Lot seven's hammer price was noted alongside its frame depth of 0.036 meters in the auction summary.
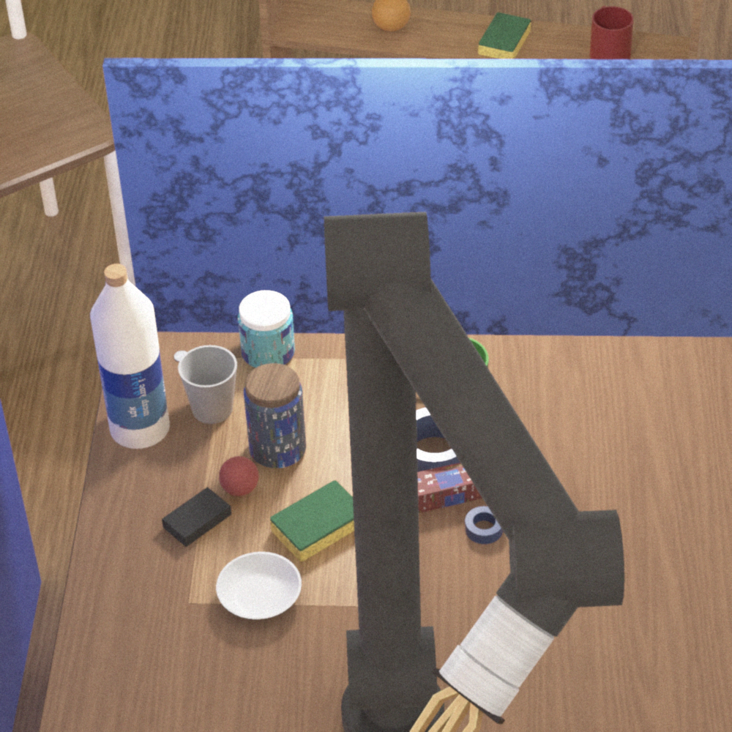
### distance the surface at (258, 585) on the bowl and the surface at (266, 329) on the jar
About 0.42 meters.

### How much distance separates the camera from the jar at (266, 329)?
About 3 meters.

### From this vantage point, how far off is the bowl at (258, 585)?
About 2.77 meters.

